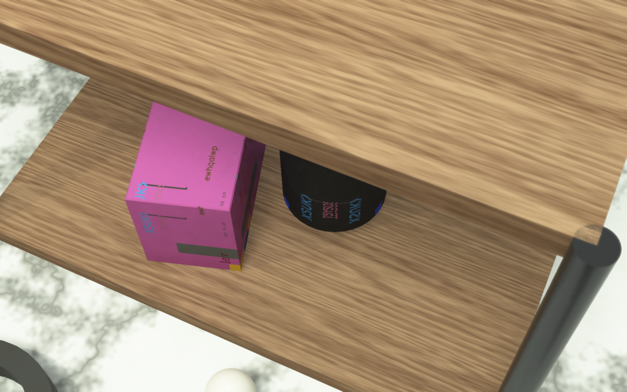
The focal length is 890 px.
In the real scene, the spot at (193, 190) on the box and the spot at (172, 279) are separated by 81mm, point to point.
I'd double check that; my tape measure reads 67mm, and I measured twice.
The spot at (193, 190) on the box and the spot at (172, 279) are 67mm apart.
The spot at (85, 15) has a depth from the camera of 292mm.
